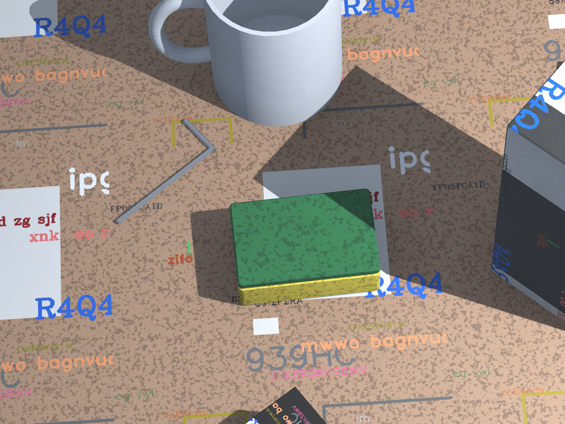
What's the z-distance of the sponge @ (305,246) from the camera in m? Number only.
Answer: 1.37
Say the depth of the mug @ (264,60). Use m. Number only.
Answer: 1.37
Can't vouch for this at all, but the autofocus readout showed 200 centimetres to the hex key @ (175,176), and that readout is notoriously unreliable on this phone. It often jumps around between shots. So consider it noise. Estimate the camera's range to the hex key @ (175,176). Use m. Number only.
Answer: 1.42
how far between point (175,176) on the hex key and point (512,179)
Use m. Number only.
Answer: 0.25
